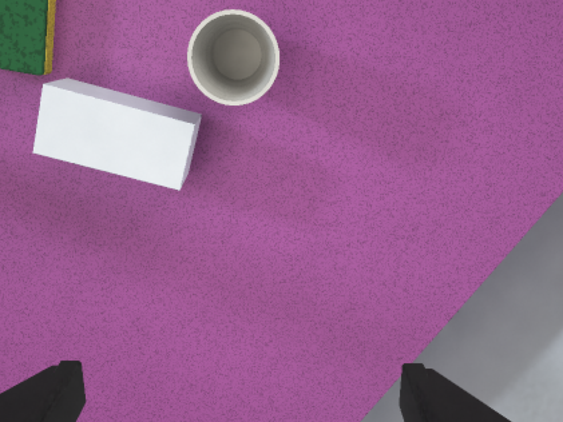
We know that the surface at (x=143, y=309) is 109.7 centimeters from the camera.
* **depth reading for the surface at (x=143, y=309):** 109.7 centimeters
